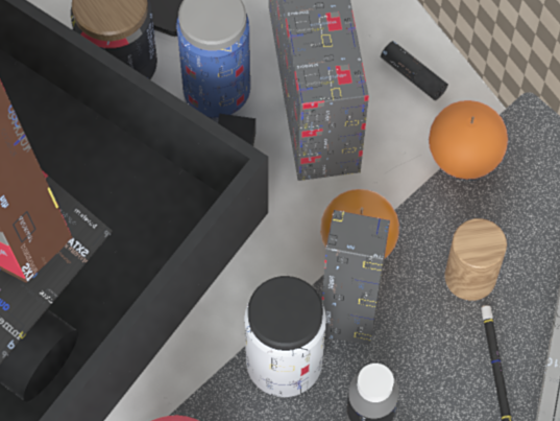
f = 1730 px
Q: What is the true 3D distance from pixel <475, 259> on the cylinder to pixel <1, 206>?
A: 0.43 metres.
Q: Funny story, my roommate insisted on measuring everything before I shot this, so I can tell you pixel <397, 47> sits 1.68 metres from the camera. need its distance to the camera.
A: 1.68 metres.
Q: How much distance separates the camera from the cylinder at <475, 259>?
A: 1.52 metres.
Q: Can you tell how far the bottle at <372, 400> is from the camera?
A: 1.46 metres.
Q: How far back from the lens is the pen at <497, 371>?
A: 1.55 metres.
